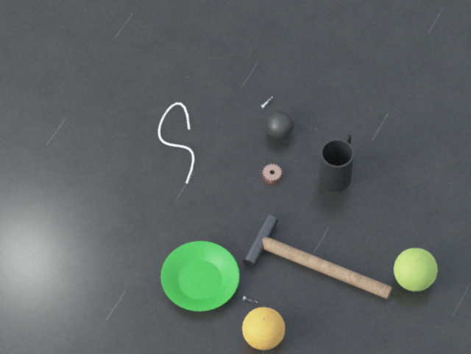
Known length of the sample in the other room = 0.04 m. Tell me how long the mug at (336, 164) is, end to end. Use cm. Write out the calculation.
Distance ≈ 323.3 cm
Endpoints: (334, 192), (338, 139)
Apparent size = √((338 − 334)² + (192 − 139)²) = 53 px
Focal length ≈ 1620 px
Actual size = distance × apparent size ÷ focal length = 323.3 × 53 ÷ 1620 = 10.6 cm
